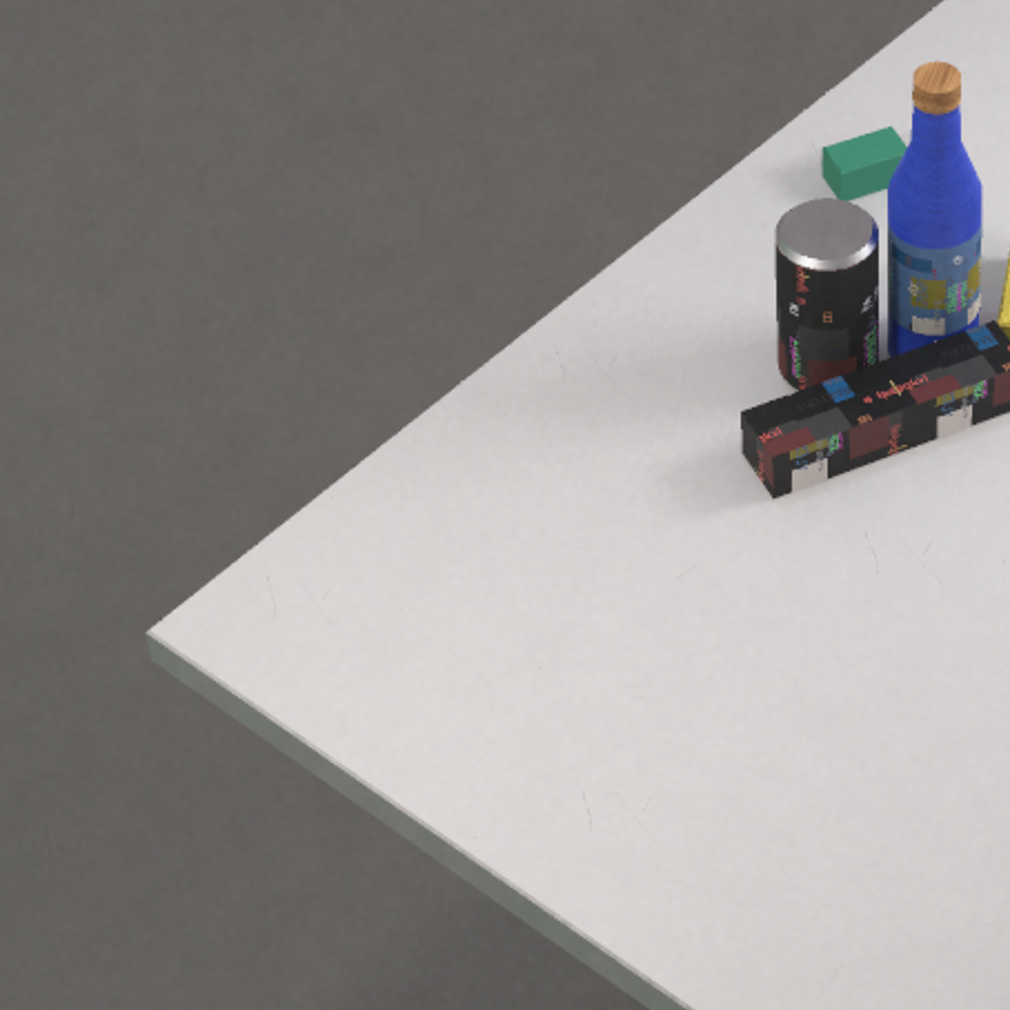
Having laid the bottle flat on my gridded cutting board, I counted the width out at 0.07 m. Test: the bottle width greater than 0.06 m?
Yes.
